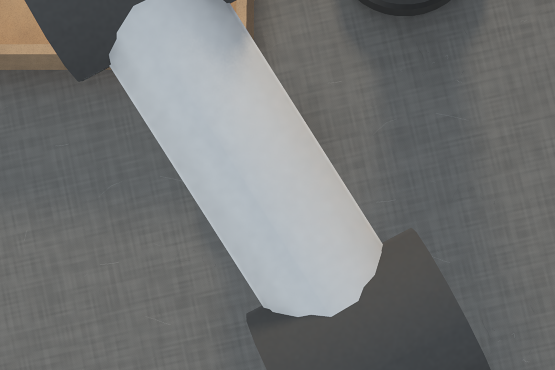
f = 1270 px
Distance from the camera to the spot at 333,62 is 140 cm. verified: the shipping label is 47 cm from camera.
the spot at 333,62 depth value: 140 cm.
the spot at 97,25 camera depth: 68 cm.
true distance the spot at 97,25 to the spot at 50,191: 75 cm.
